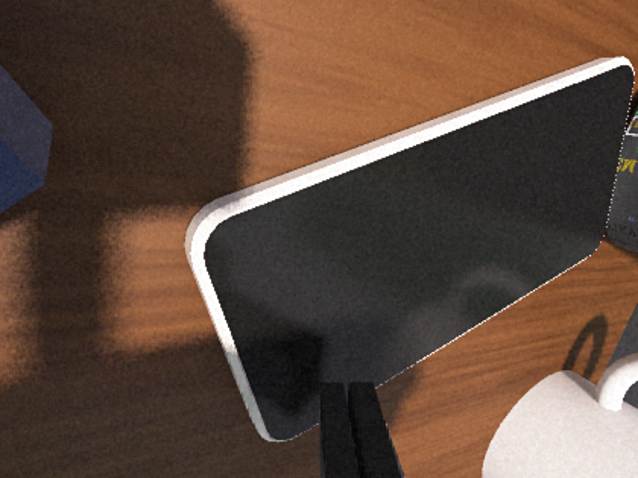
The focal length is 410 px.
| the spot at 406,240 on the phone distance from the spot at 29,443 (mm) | 96 |
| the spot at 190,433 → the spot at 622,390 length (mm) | 177 |
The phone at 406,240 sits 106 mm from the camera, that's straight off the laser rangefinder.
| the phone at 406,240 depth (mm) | 106 |
